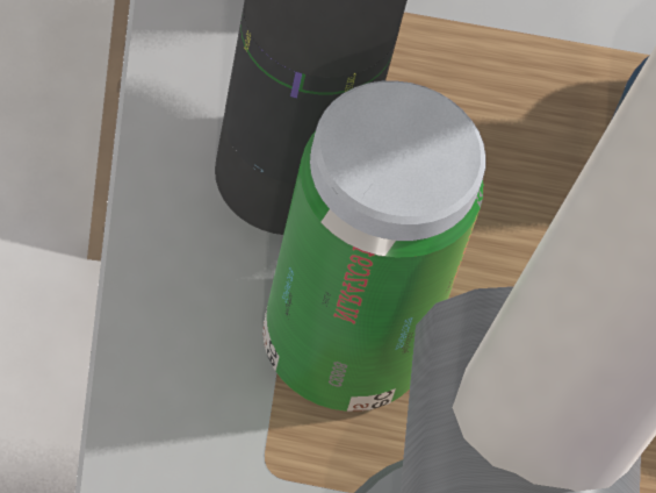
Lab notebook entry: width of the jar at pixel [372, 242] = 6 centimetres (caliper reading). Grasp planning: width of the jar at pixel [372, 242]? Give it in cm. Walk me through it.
Actual span = 6.0 cm, as given
So the width is 6.0 cm.
